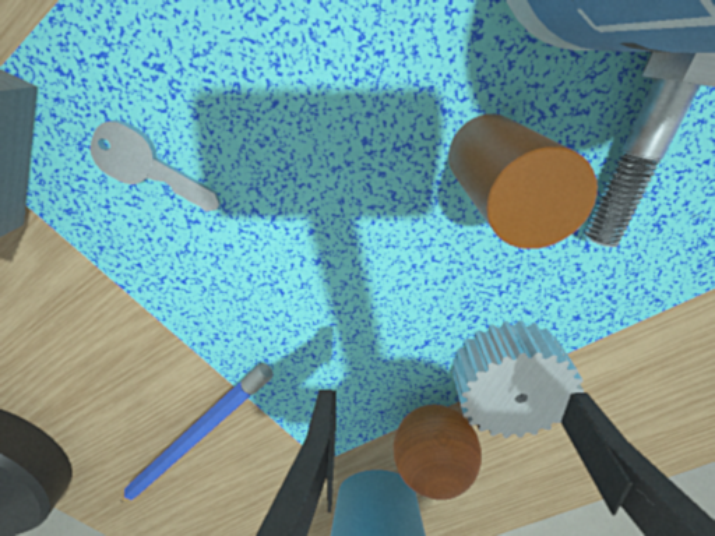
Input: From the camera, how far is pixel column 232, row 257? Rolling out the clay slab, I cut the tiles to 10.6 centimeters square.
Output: 15.8 centimeters
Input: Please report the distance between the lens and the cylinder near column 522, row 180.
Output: 9 centimeters
